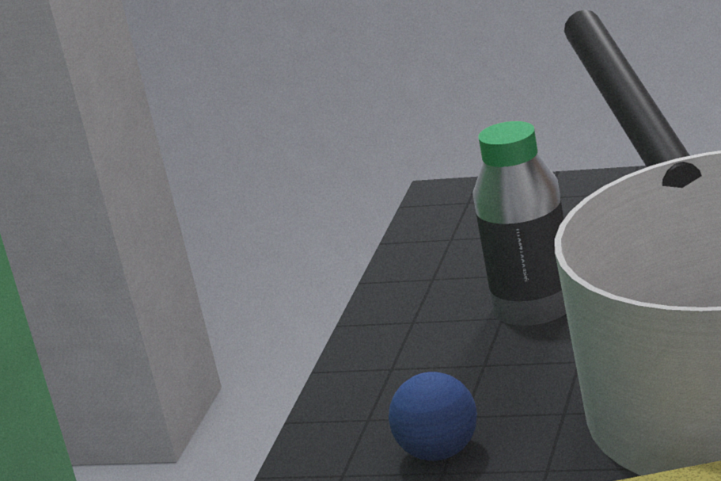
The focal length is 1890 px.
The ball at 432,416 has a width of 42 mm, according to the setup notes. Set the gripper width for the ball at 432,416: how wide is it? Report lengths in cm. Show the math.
Physical span ≈ 4.2 cm (as stated)
Answer: 4.2 cm
